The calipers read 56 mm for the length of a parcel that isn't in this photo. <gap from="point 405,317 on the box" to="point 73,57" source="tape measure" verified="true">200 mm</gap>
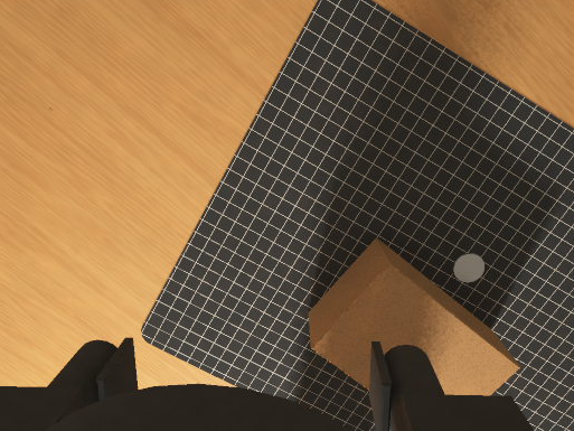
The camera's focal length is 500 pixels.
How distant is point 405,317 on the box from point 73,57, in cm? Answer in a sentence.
The 3D distance between point 405,317 on the box and point 73,57 comes to 20cm.
